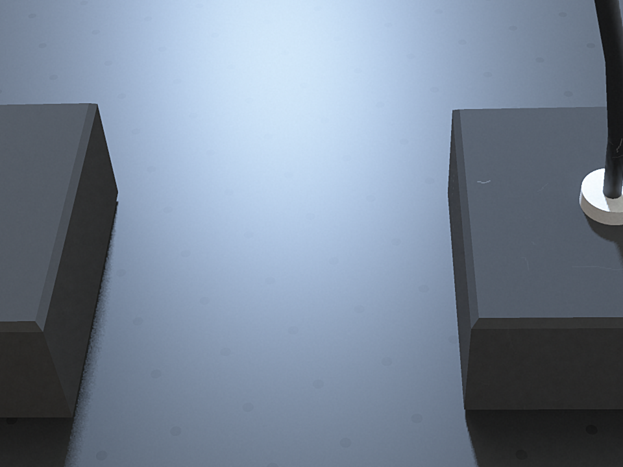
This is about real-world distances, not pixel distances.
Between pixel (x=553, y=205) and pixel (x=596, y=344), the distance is 44 millimetres.
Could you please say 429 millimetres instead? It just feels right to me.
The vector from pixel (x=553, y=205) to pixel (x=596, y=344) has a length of 44 millimetres.
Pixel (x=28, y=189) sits 331 millimetres from the camera.
